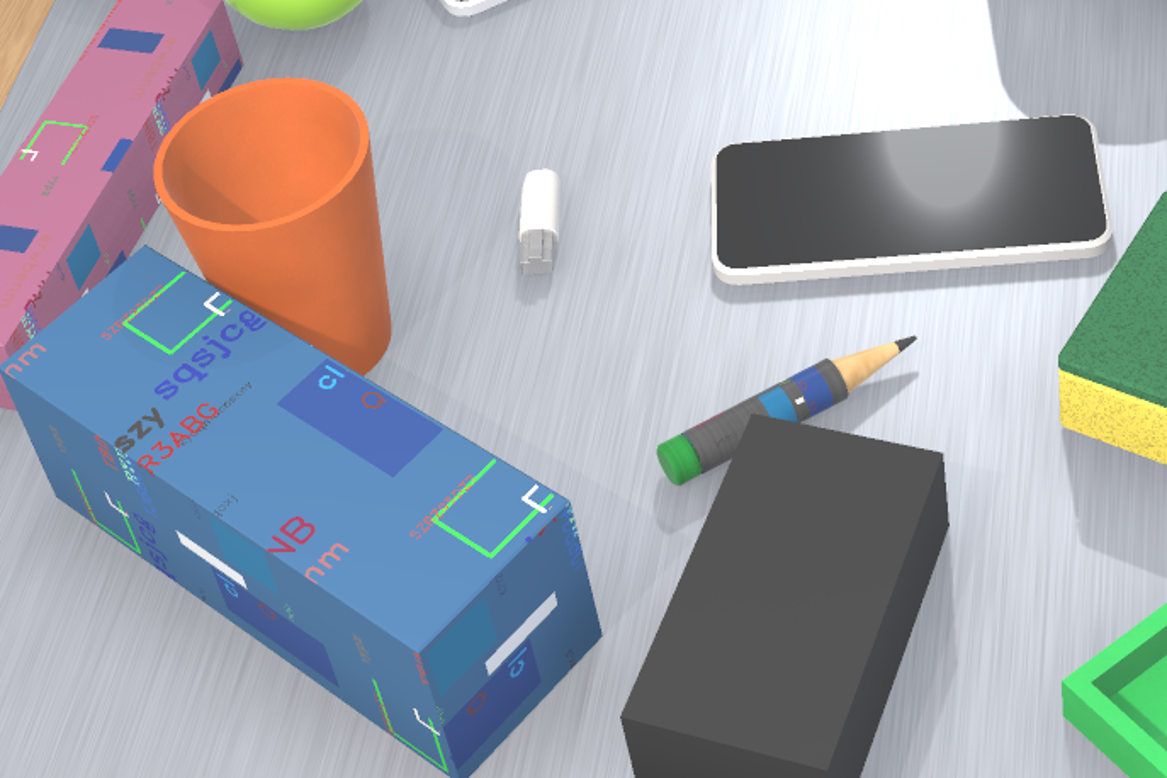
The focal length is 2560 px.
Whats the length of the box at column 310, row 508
Roughly 21 centimeters.
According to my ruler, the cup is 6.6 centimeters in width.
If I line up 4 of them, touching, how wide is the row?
That comes to 26.4 centimeters.
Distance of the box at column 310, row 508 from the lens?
78.4 centimeters.
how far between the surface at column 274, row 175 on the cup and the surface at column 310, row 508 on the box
16.8 centimeters
